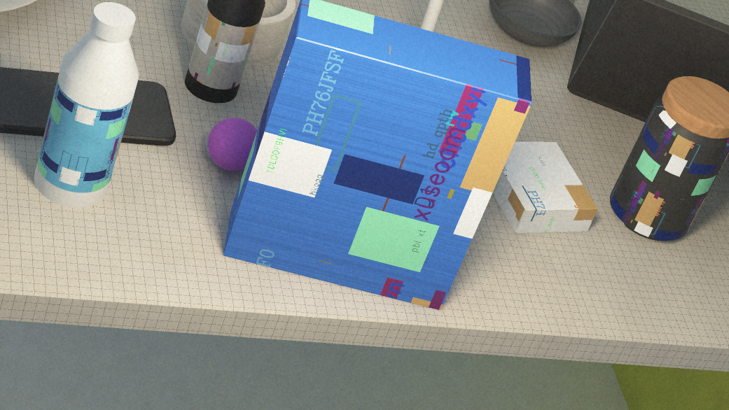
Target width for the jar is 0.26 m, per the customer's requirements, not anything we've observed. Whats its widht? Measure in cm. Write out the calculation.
Depth ≈ 150.7 cm
Opposite edges: (637, 139), (715, 178)
Size in the image = √((715 − 637)² + (178 − 139)²) = 87 px
Focal length ≈ 1780 px
Physical size = depth × size in the image / focal length = 150.7 × 87 / 1780 = 7.4 cm
